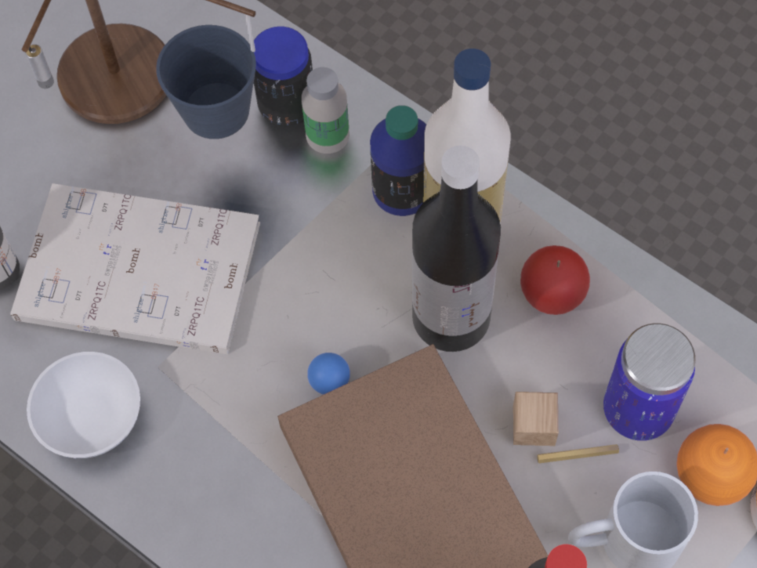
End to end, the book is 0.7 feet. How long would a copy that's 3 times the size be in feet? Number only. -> 2.1
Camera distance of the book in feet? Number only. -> 4.7
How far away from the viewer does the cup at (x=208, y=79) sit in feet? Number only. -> 4.7
